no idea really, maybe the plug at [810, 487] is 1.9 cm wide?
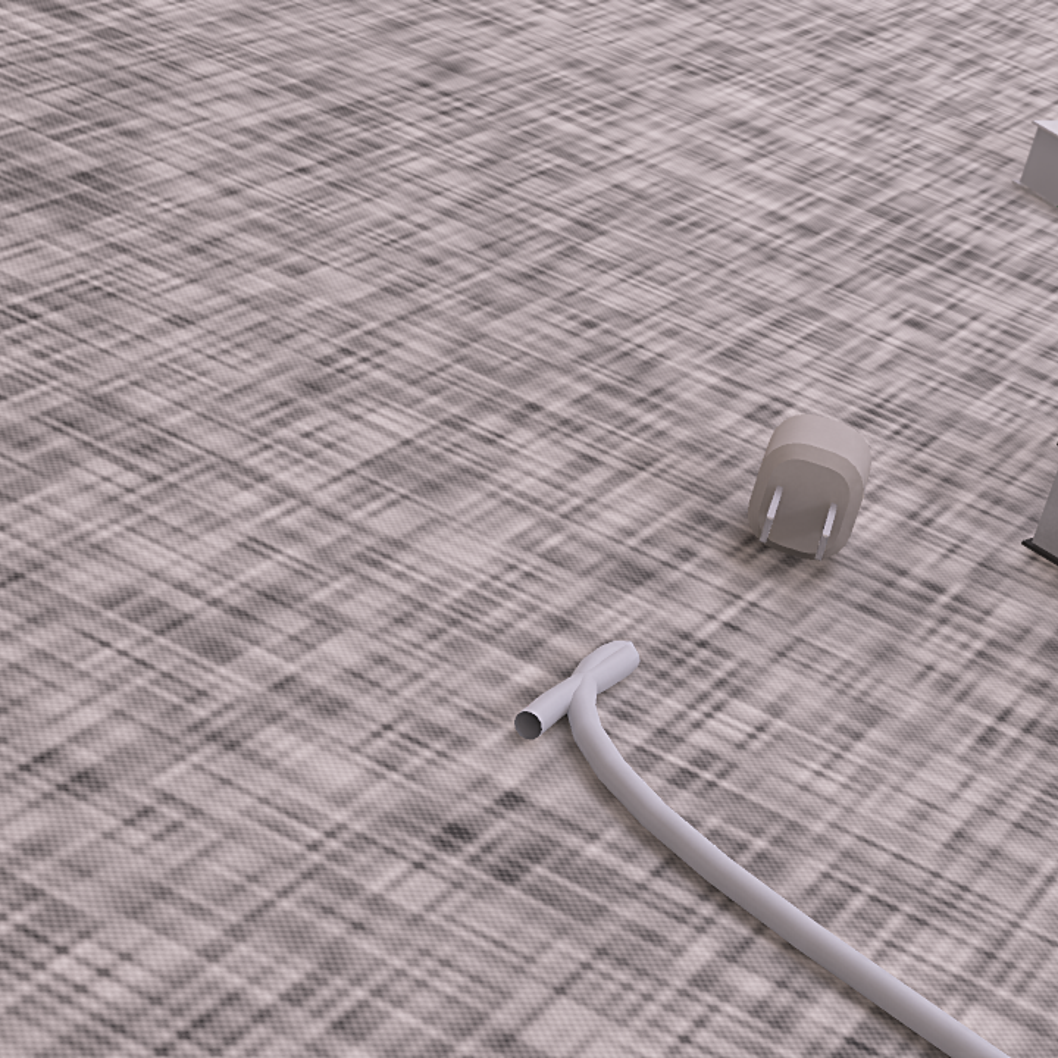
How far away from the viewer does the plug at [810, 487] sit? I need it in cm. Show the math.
Real size ≈ 2.3 cm
Opposite edges: (760, 470), (859, 503)
Size in the image = √((859 - 760)² + (503 - 470)²) = 104 px
Focal length ≈ 2930 px
Depth = focal length × real size / size in the image = 2930 × 2.3 / 104 = 64.8 cm
